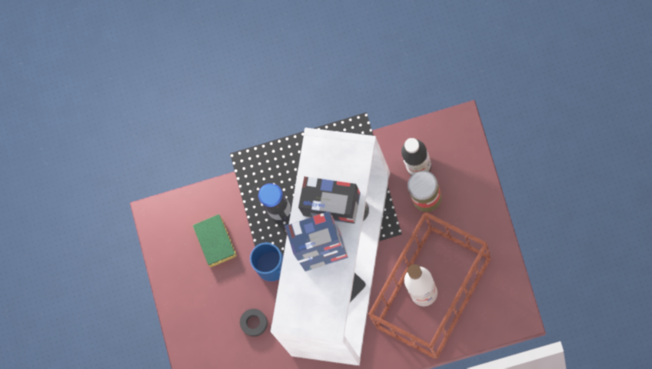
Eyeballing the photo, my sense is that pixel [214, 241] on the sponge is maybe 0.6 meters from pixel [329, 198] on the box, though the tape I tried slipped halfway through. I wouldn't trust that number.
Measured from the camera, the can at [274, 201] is 4.7 meters away.
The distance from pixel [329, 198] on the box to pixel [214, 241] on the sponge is 0.5 meters.
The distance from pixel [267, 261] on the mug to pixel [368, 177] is 0.4 meters.
